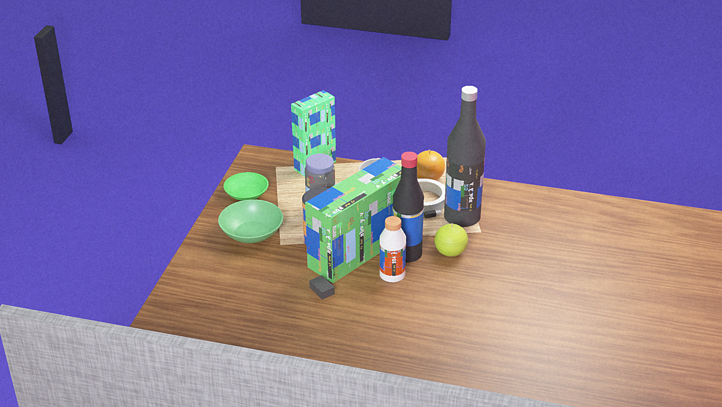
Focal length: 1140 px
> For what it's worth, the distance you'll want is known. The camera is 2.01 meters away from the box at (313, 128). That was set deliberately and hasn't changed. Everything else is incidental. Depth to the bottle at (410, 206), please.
1.79 meters
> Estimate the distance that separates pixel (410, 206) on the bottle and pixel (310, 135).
0.3 meters
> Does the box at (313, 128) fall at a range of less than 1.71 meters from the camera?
no
